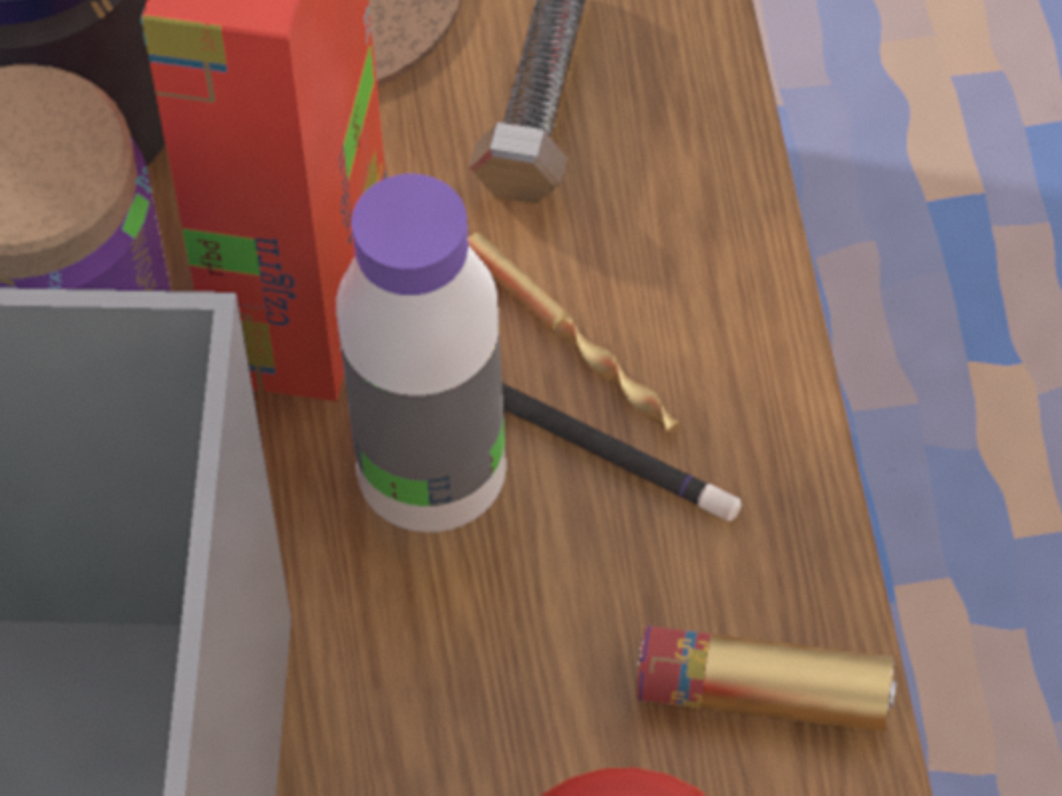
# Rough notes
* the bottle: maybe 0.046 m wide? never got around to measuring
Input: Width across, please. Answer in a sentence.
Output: The bottle measures 0.042 m across.
